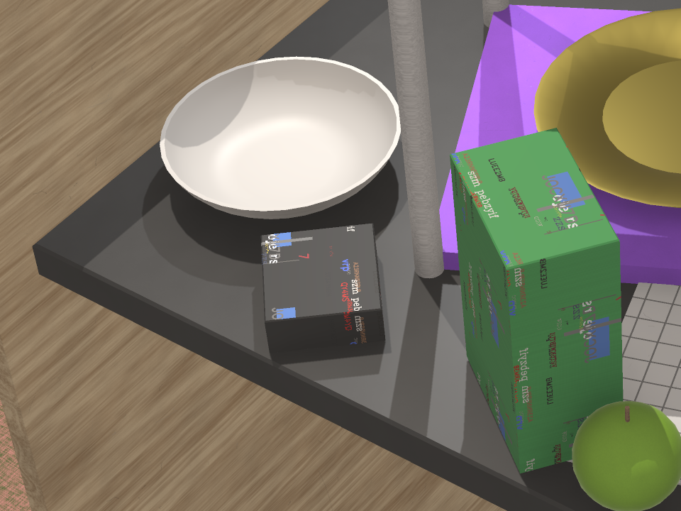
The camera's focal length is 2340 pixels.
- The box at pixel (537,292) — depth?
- 1.23 m.
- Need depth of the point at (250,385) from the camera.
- 1.86 m.
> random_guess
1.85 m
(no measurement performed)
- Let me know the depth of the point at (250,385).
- 1.86 m.
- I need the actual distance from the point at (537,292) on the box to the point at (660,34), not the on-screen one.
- 0.39 m.
